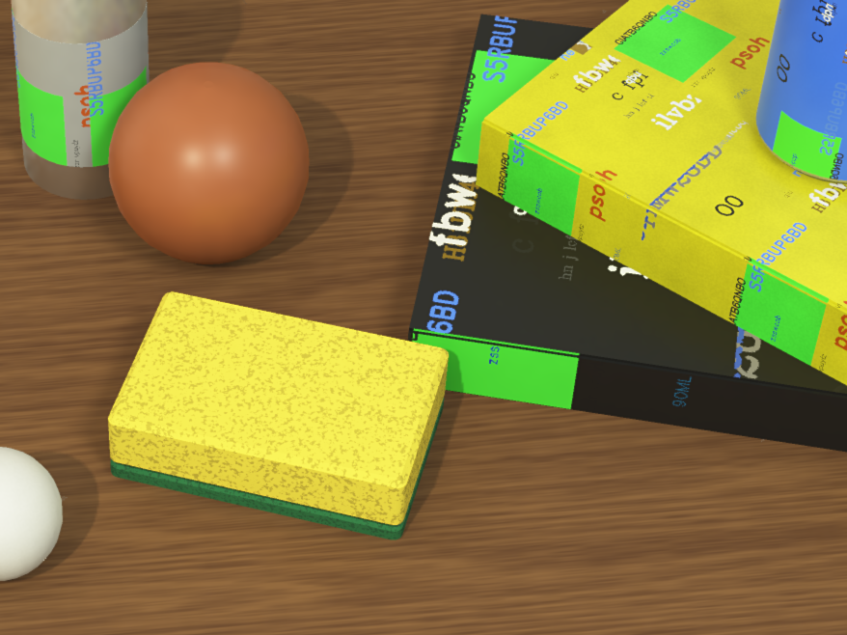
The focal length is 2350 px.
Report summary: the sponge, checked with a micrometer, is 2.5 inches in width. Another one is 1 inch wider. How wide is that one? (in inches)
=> 3.5 inches.
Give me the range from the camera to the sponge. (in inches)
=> 27.9 inches.
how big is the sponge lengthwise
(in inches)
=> 3.7 inches.
